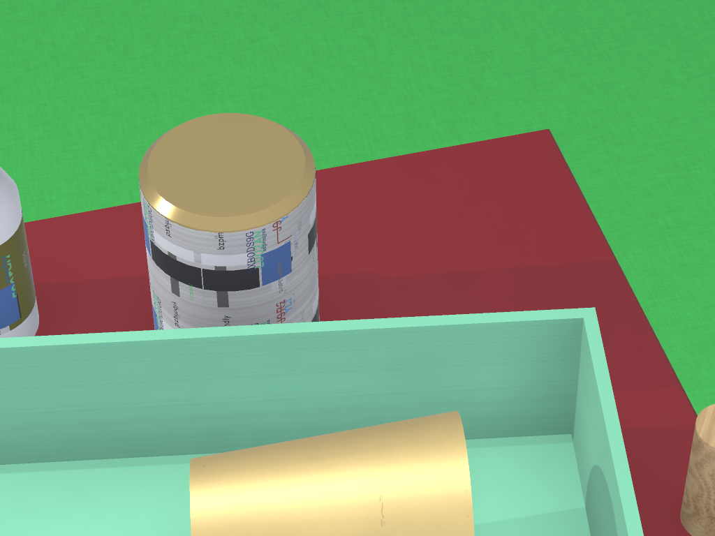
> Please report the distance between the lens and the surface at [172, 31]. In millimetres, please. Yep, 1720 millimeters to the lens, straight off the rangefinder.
That's 1720 millimeters.
